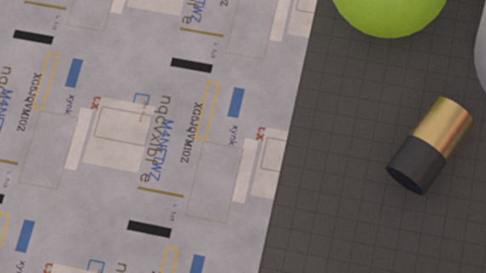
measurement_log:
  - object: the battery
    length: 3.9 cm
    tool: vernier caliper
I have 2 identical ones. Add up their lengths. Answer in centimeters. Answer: 7.8 cm
